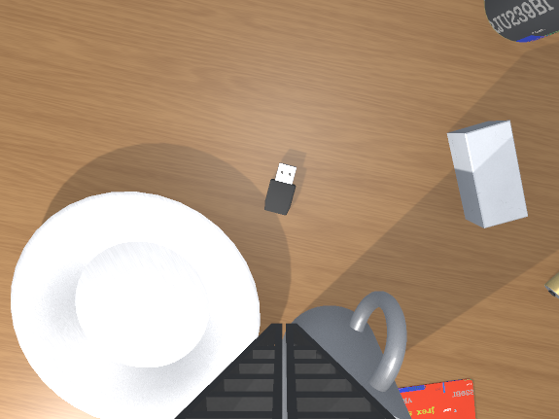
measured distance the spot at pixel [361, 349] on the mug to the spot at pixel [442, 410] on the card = 12.4 cm
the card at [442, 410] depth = 31.2 cm
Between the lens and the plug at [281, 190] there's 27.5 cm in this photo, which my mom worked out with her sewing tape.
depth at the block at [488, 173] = 25.1 cm
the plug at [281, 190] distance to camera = 27.5 cm
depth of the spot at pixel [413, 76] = 26.7 cm
